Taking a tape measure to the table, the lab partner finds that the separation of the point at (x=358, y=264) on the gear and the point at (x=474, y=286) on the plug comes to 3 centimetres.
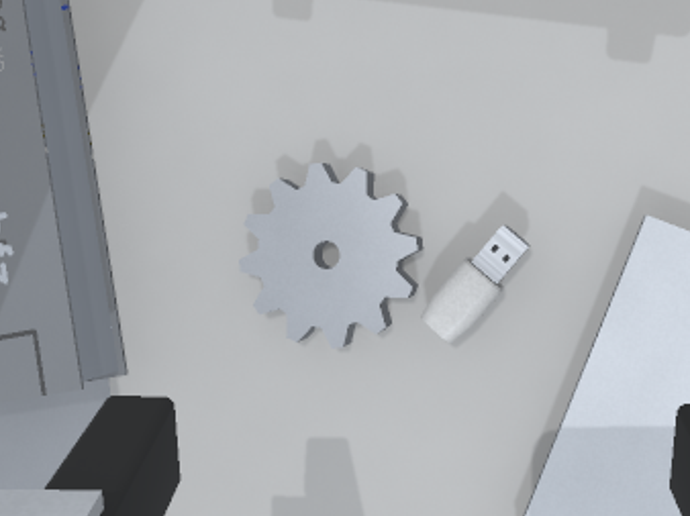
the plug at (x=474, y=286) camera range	21 centimetres
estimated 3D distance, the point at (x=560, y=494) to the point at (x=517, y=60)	10 centimetres
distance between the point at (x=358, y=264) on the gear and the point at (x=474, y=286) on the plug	3 centimetres
